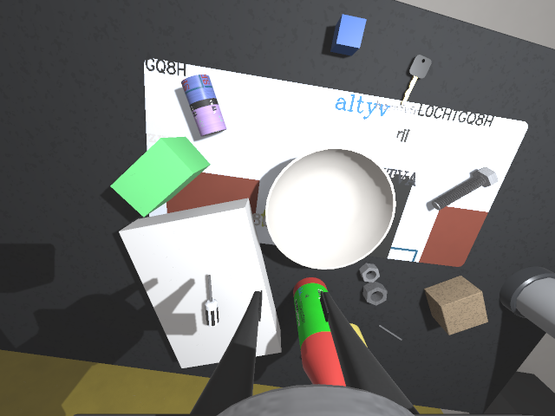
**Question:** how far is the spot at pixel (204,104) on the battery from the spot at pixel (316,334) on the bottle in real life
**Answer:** Roughly 299mm

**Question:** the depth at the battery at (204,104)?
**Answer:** Roughly 255mm

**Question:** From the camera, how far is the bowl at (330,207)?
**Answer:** Roughly 328mm

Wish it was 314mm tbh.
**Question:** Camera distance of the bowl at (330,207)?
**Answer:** Roughly 328mm

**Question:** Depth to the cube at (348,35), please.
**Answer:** Roughly 243mm

